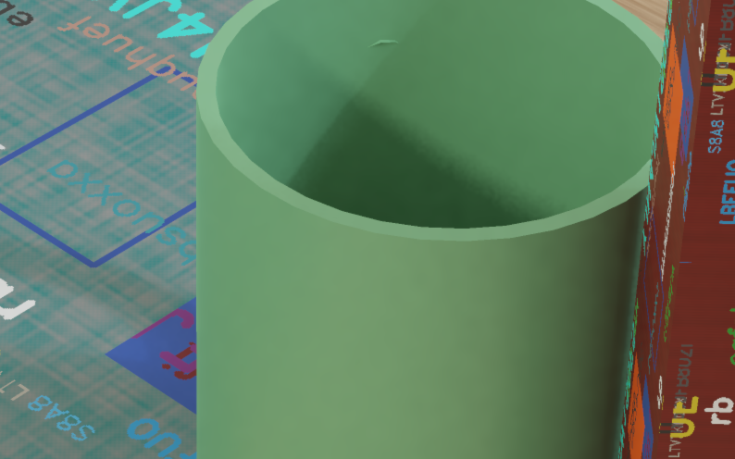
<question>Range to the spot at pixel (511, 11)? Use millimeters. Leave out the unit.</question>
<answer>524</answer>
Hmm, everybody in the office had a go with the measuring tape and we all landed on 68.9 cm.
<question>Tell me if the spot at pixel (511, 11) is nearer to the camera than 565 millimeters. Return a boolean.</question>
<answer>false</answer>
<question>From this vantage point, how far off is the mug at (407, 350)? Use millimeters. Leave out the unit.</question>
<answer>625</answer>
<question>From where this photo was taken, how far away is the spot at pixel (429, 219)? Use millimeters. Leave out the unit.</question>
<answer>728</answer>
